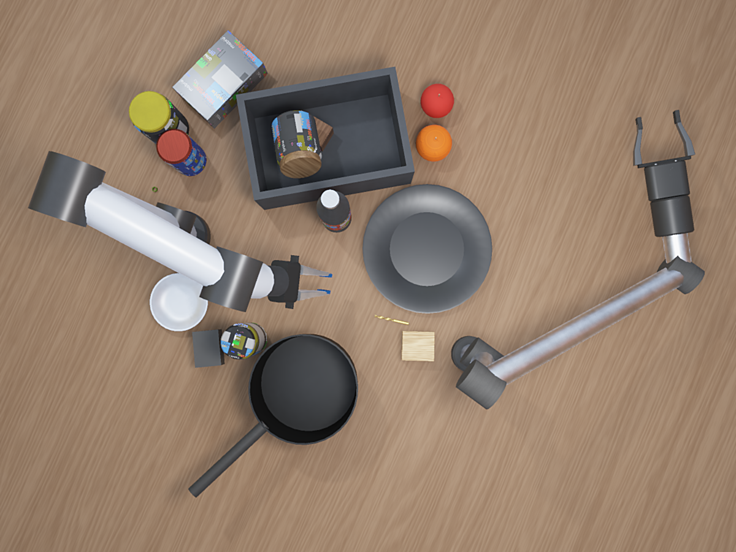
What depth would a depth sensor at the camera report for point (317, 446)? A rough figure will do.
Point (317, 446) sits about 1.35 meters away.

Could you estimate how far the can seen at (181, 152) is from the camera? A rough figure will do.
Approximately 1.26 meters.

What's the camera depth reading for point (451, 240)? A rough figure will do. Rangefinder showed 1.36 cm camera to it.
I think there's been a mix-up: it looks like 1.36 meters, not 1.36 cm.

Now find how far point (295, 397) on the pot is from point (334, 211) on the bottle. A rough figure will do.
My estimate is 0.4 meters.

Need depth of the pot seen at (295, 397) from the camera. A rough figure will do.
Approximately 1.35 meters.

